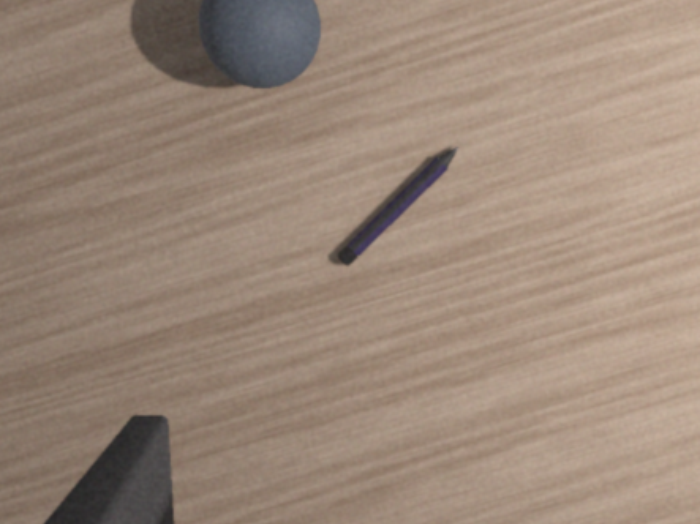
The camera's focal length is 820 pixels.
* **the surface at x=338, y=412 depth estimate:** 0.471 meters
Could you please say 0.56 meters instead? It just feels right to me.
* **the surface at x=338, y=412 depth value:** 0.471 meters
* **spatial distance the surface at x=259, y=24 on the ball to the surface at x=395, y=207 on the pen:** 0.119 meters
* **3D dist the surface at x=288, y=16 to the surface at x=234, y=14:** 0.023 meters
